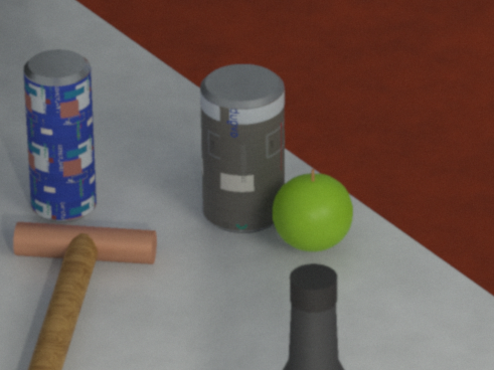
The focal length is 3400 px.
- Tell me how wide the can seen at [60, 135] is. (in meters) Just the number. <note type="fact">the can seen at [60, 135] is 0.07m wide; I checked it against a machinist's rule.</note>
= 0.07
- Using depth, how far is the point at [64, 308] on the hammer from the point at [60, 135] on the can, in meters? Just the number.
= 0.23
